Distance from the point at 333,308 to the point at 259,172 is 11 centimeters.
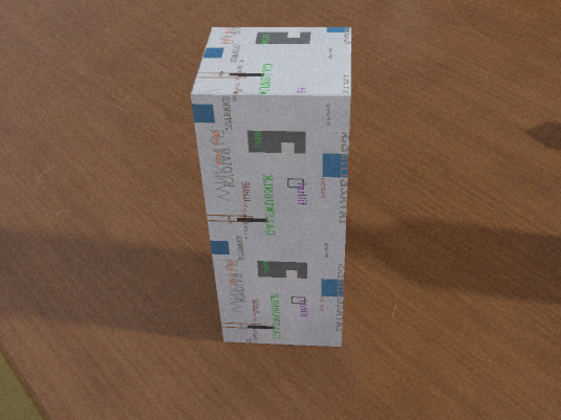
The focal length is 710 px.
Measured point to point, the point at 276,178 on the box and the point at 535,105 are 37.9 centimeters apart.
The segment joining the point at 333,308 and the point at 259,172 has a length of 11 centimeters.
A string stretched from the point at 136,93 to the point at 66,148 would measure 10 centimeters.
